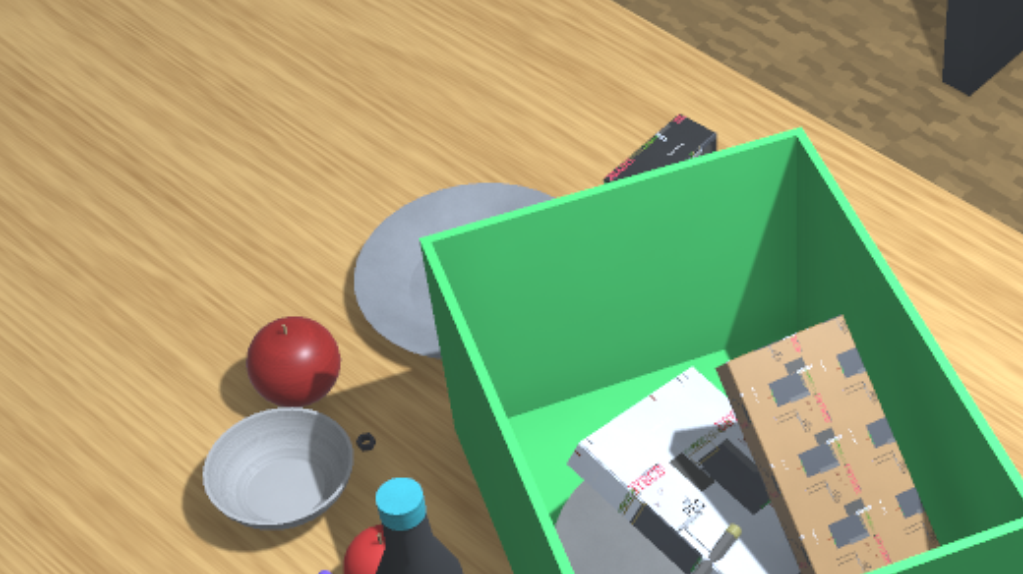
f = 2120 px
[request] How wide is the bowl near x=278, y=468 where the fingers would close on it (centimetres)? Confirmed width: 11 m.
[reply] 11 m can't be right. It looks like about 11 centimeters.
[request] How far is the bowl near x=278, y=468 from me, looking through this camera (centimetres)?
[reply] 166 centimeters
